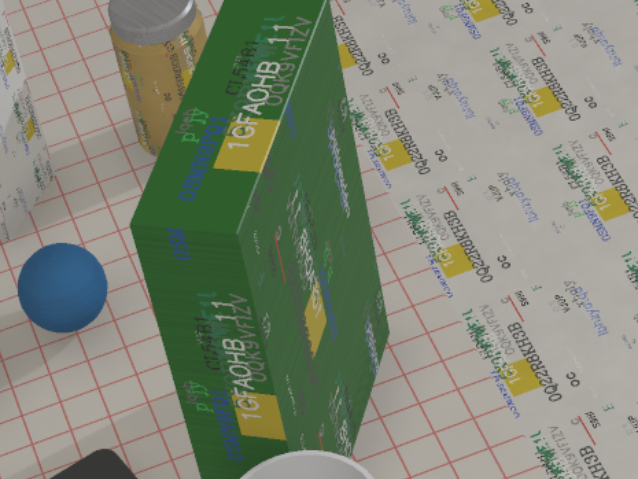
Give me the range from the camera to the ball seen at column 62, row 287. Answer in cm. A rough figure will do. 152 centimeters
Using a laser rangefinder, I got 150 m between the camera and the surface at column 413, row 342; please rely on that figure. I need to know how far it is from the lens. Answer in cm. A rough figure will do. 150 m can't be right. It looks like about 151 centimeters.
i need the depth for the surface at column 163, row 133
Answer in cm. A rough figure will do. 163 centimeters
